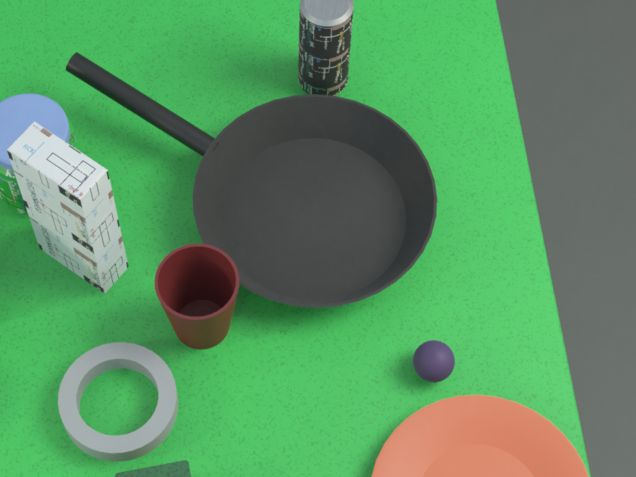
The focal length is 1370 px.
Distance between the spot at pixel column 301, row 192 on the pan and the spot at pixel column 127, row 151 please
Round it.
19 cm

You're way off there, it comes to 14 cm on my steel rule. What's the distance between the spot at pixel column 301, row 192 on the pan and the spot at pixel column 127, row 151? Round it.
14 cm

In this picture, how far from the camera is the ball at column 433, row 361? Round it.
96 cm

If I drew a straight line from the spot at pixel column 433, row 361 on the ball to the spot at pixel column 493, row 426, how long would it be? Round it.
6 cm

